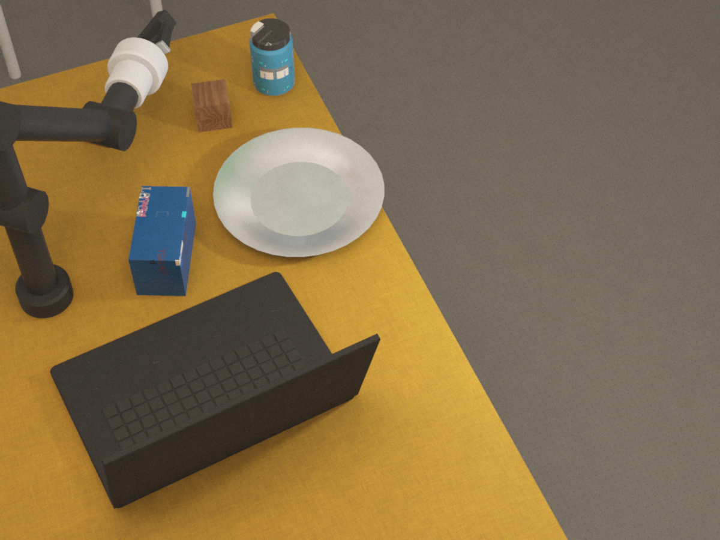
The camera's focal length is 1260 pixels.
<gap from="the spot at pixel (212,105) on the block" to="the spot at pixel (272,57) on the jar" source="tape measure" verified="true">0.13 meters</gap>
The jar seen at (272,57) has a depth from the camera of 2.1 meters.
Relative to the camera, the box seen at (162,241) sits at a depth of 1.87 meters.
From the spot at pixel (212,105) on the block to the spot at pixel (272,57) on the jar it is 0.13 meters.
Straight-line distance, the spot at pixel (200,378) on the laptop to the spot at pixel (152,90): 0.49 meters.
